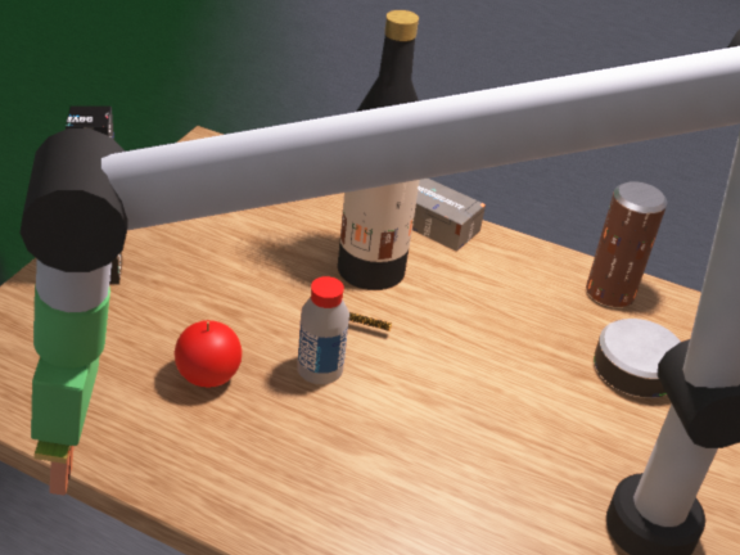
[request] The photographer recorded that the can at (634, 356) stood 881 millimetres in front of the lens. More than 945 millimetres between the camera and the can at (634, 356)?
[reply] No.
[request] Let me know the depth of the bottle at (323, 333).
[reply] Approximately 843 millimetres.
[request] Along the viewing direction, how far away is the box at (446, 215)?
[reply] Approximately 1028 millimetres.
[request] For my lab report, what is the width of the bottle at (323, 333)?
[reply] Approximately 40 millimetres.
